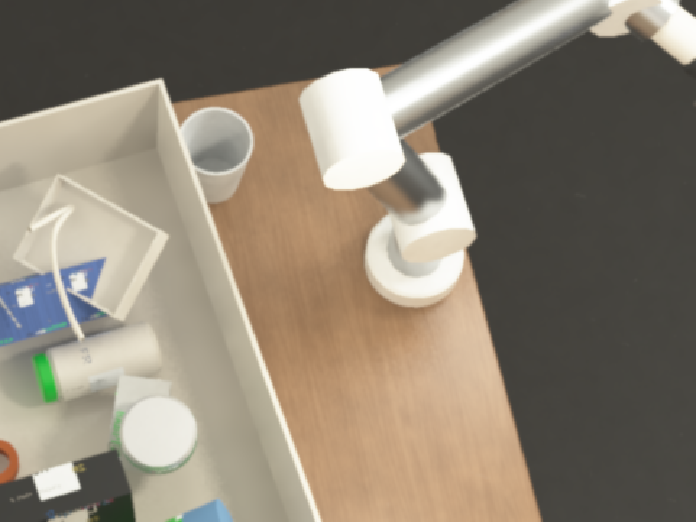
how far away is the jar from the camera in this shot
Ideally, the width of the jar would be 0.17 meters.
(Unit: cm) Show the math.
Actual size ≈ 5.9 cm
Endpoints: (90, 338), (105, 388)
Apparent size = sqrt((105 - 90)^2 + (388 - 338)^2) = 52 px
Focal length ≈ 2530 px
Distance from the camera = focal length * actual size / apparent size = 2530 * 5.9 / 52 = 287.1 cm
